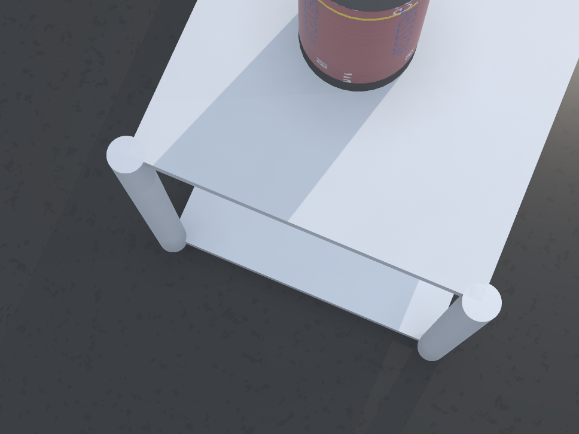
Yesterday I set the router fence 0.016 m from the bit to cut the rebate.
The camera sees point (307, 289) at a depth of 0.92 m.
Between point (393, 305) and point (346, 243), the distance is 0.25 m.
